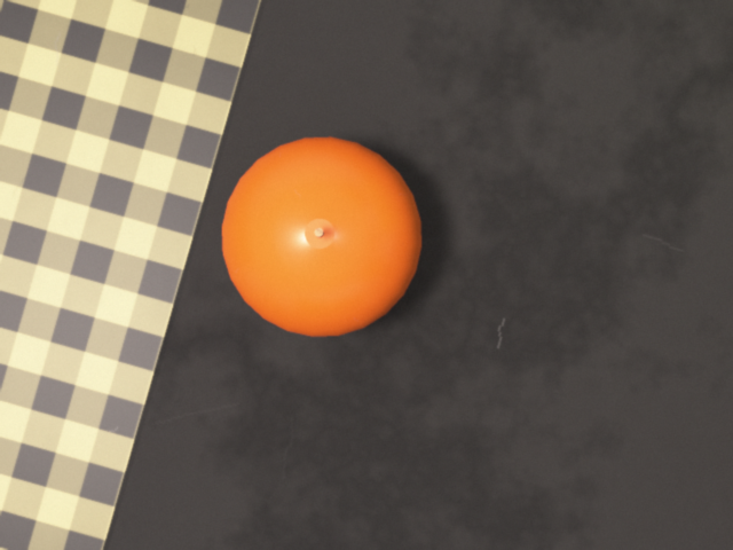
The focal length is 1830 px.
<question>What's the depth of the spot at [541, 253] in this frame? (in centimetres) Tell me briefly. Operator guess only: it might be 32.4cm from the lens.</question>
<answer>60.3cm or so.</answer>
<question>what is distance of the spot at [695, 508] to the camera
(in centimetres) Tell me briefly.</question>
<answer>Estimated at 60.2cm.</answer>
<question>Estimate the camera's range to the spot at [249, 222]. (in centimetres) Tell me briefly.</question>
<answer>Approximately 55.3cm.</answer>
